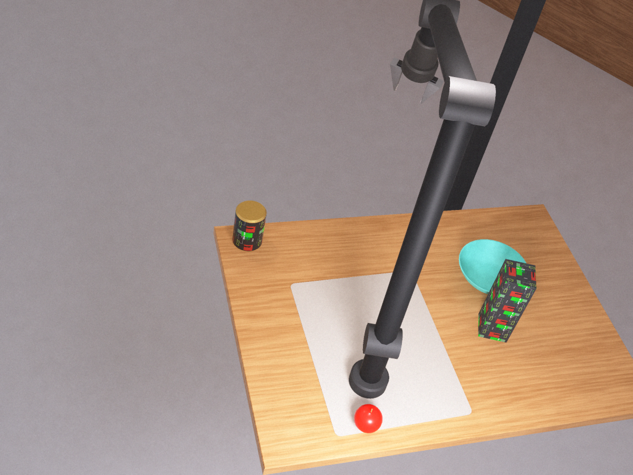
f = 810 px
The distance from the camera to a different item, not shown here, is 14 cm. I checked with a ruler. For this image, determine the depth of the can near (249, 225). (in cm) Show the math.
Actual span: about 7.0 cm
Endpoints: (234, 224), (263, 227)
Span in pixels = sqrt((263 - 234)^2 + (227 - 224)^2) = 29 px
Depth = focal length * actual span / span in pixels = 810 * 7.0 / 29 = 195.5 cm
